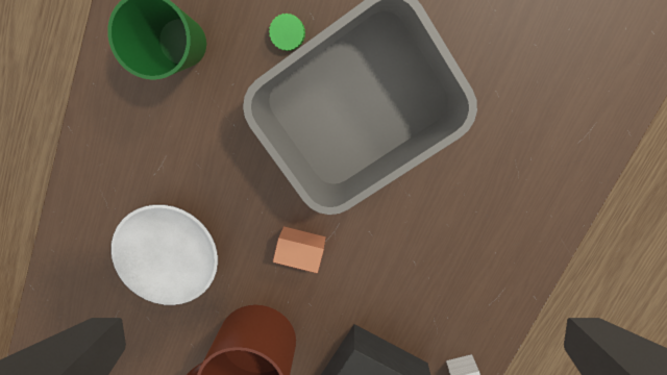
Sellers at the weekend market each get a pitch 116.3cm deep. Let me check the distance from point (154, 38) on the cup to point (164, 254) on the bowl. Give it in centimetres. Approximately 22.7cm
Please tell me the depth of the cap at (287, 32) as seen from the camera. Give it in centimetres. Approximately 42.1cm
